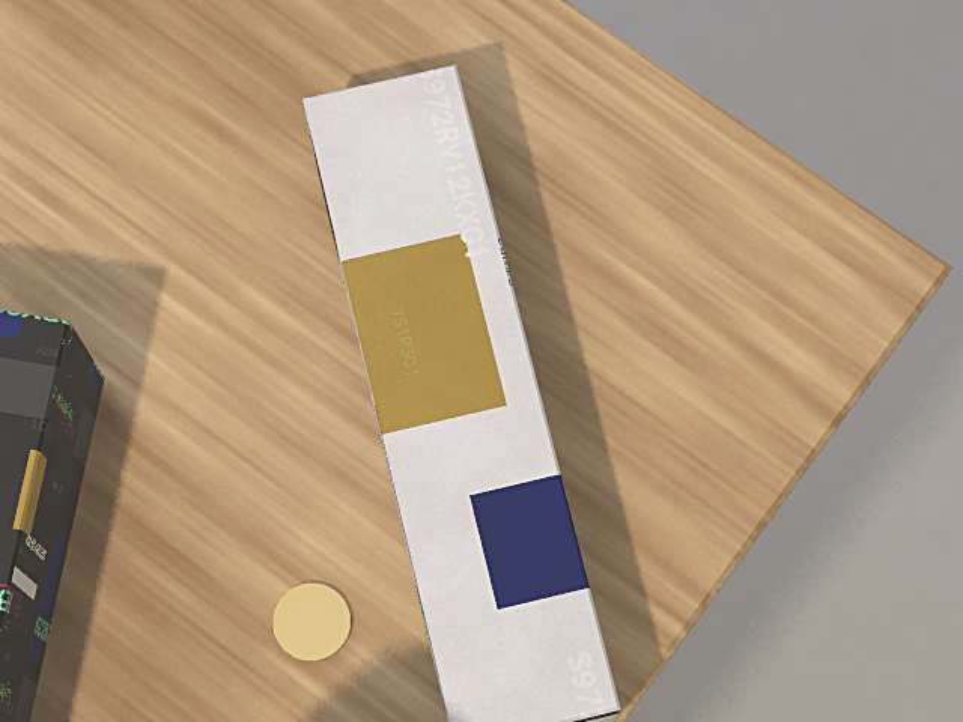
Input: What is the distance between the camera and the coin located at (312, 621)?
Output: 62.8 cm
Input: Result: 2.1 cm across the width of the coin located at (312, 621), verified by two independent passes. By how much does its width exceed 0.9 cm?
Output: 1.2 cm
